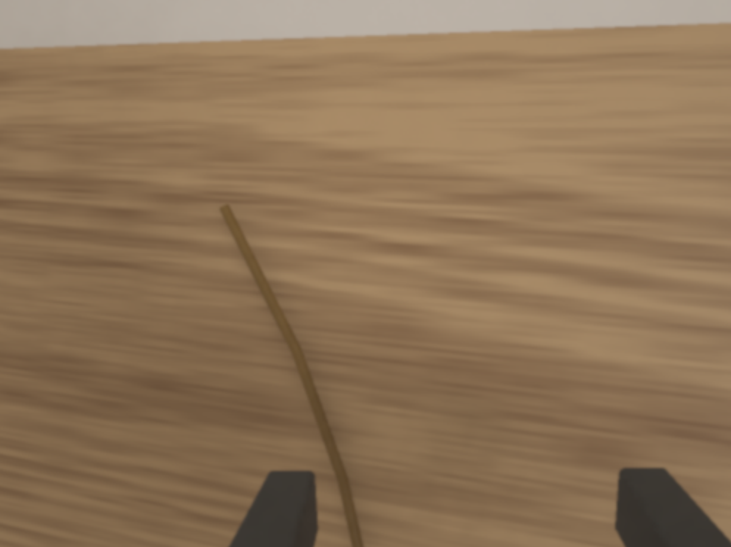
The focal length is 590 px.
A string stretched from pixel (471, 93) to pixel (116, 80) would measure 11.5 cm.
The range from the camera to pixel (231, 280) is 18.2 cm.
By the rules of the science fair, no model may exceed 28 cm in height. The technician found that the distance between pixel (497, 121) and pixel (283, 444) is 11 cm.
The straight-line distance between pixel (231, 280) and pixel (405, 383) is 6.1 cm.
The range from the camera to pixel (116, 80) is 19.5 cm.
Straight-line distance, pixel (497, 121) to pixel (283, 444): 11 cm.
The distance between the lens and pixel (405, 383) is 16.4 cm.
